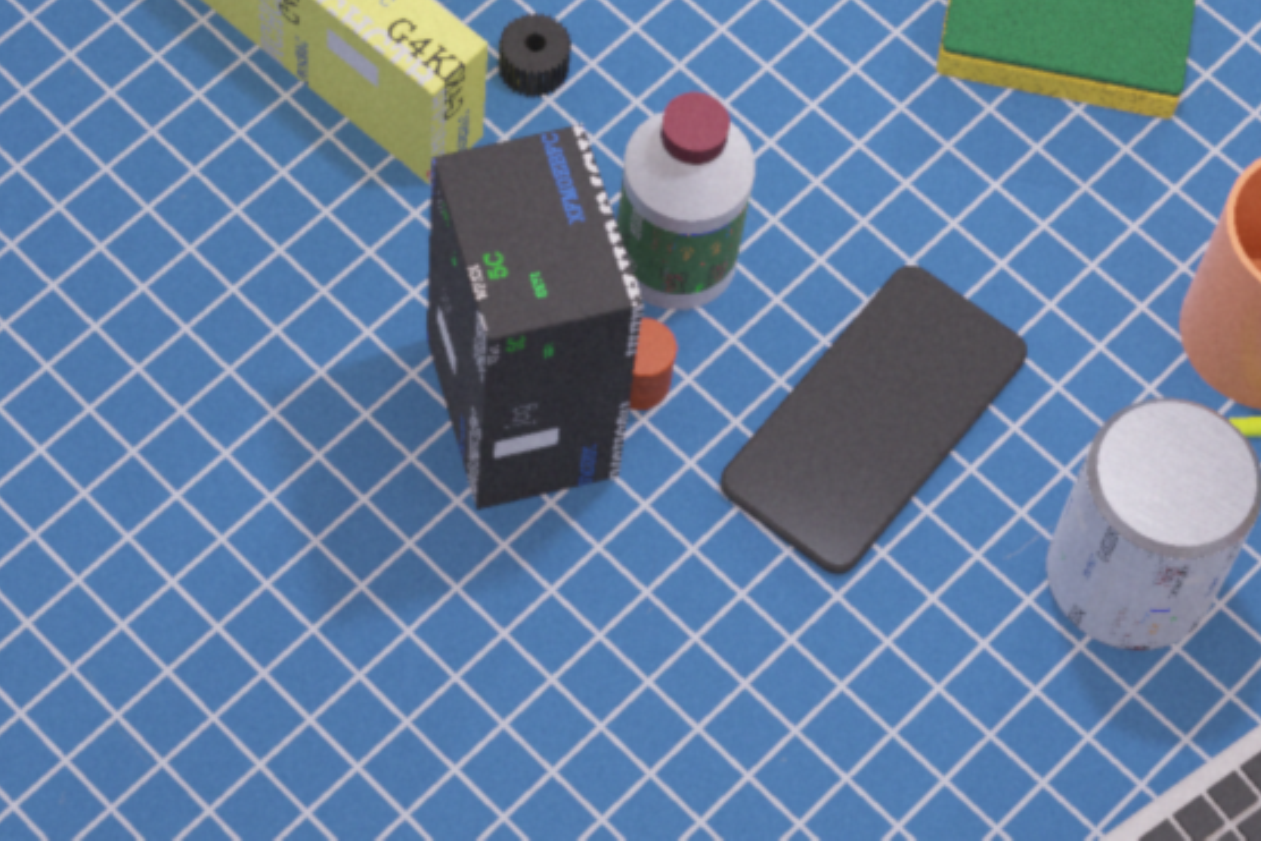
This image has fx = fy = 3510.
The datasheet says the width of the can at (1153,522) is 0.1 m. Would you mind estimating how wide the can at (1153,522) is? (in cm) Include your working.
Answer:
True size = 10.0 cm (from the question)
So the width is 10.0 cm.
